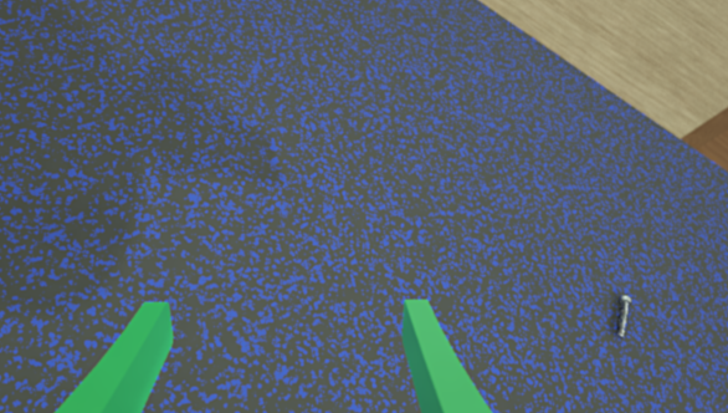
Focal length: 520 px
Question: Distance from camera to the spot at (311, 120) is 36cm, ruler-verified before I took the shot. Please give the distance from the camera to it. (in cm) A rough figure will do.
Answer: Using the given value, 36cm.

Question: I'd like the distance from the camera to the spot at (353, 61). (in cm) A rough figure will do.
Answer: It's 41cm away.

